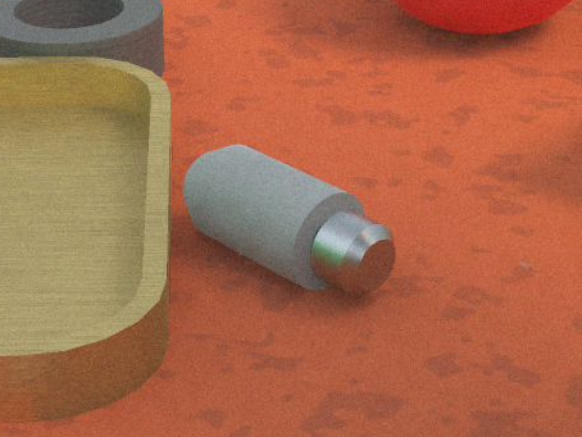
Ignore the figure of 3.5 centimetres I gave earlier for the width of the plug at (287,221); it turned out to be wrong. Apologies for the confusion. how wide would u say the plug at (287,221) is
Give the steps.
Depth ≈ 34.6 cm
Endpoints: (266, 267), (312, 176)
Span in the image = √((312 − 266)² + (267 − 176)²) = 102 px
Focal length ≈ 1580 px
Real span = depth × span in the image ÷ focal length = 34.6 × 102 ÷ 1580 = 2.2 cm
